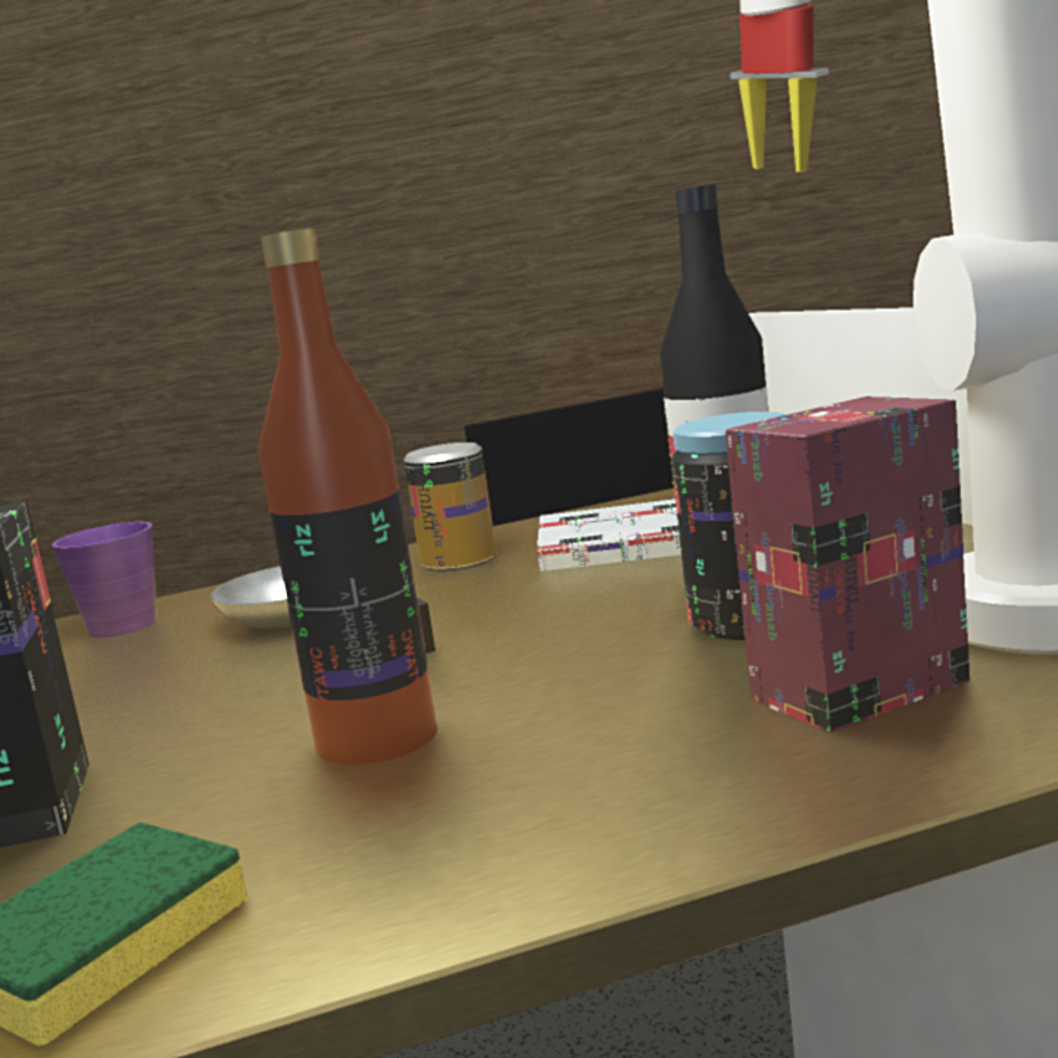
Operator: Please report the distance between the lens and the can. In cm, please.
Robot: Approx. 101 centimeters.
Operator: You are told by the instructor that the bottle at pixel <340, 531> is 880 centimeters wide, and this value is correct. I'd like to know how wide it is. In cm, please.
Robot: That 880 centimeters doesn't fit this picture. I'd estimate 7.4 centimeters.
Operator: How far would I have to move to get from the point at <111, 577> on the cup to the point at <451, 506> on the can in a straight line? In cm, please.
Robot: Approx. 31 centimeters.
